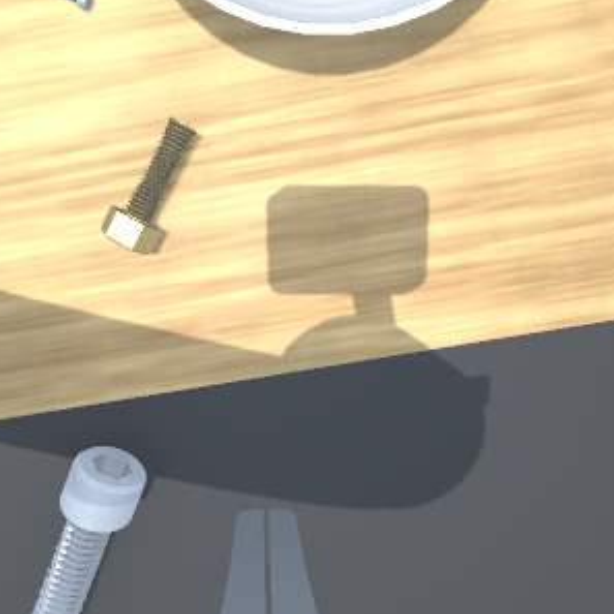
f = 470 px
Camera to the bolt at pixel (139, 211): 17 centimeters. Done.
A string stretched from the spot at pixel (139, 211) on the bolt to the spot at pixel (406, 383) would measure 13.4 centimeters.
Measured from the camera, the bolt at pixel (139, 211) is 17 centimeters away.
